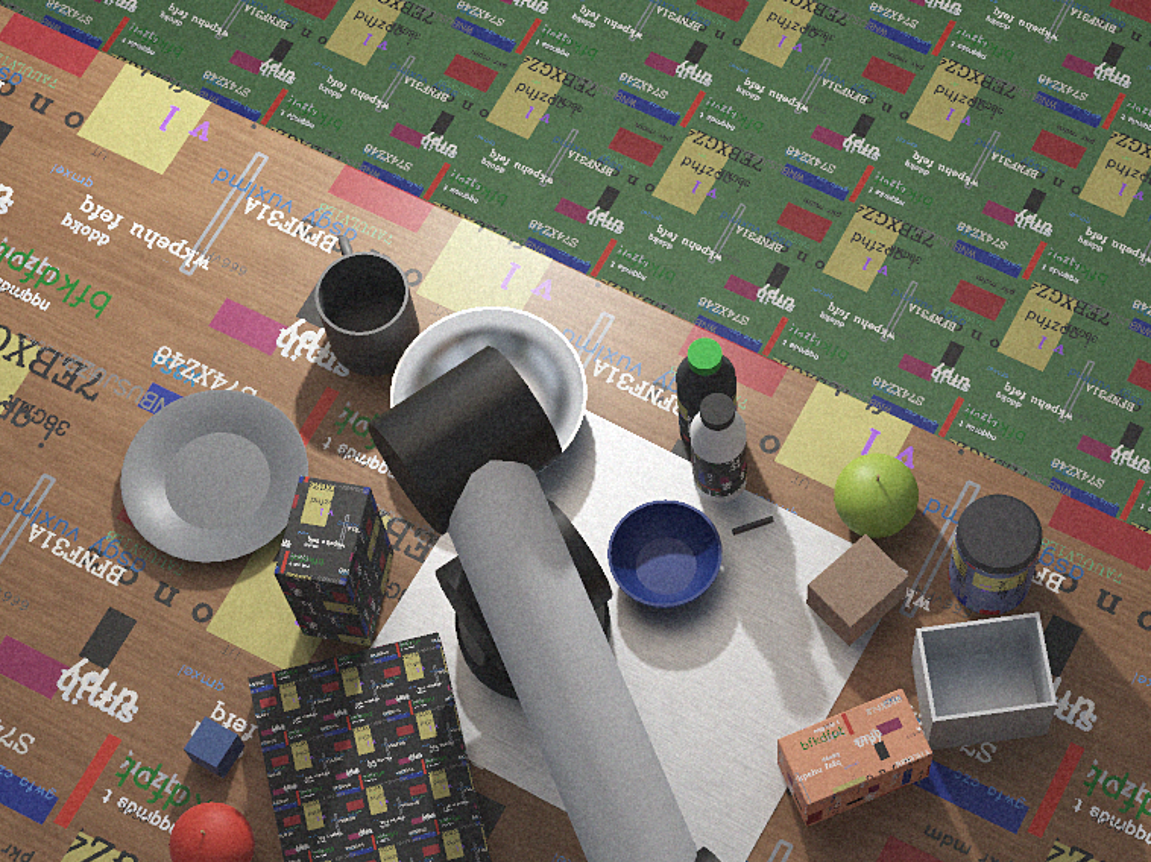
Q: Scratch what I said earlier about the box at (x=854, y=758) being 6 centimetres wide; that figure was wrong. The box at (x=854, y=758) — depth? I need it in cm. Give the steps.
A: True size ~ 7.8 cm
Edge pixels: (837, 716), (872, 798)
Apparent size = sqrt((872 - 837)**2 + (798 - 716)**2) = 89 px
Focal length ~ 2610 px
Distance = focal length * true size / apparent size = 2610 * 7.8 / 89 = 228.7 cm
